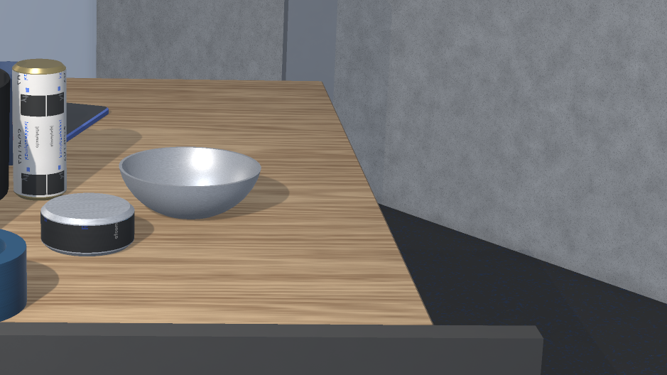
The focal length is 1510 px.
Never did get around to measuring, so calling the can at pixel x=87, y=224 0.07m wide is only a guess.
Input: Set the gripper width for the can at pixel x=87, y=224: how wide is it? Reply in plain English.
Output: The physical width of the can at pixel x=87, y=224 comes out to 0.08m.
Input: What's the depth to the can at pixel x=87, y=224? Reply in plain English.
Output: The camera sees the can at pixel x=87, y=224 at a depth of 1.33m.
